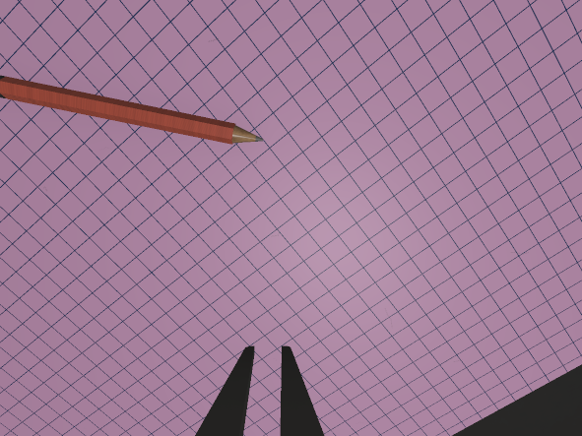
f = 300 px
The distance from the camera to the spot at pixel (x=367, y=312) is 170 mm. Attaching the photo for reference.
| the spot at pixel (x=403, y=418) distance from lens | 191 mm |
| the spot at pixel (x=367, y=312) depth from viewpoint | 170 mm |
